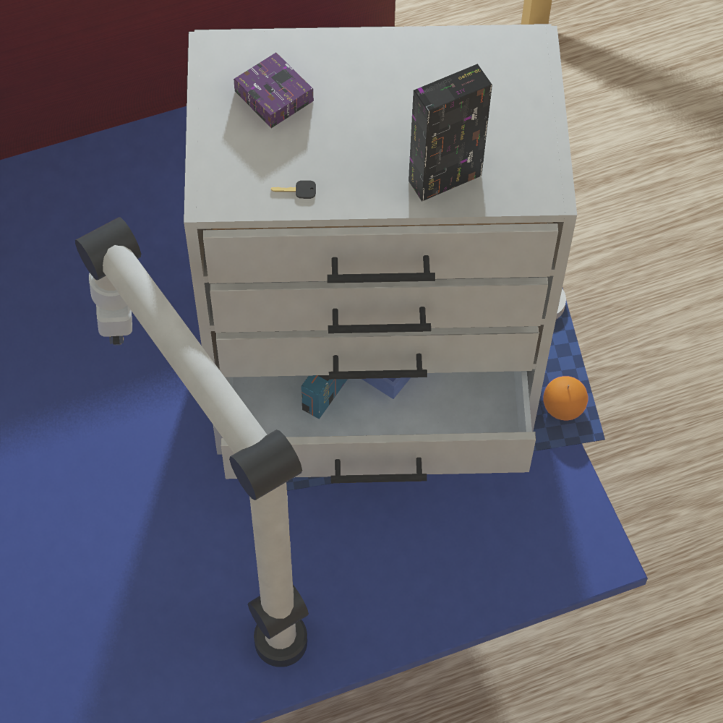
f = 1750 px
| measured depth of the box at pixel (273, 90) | 2.22 m |
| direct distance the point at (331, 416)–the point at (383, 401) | 0.08 m |
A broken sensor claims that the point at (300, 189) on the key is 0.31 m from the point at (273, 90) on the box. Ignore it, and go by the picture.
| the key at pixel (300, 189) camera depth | 2.17 m |
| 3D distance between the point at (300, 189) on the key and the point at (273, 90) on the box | 0.14 m |
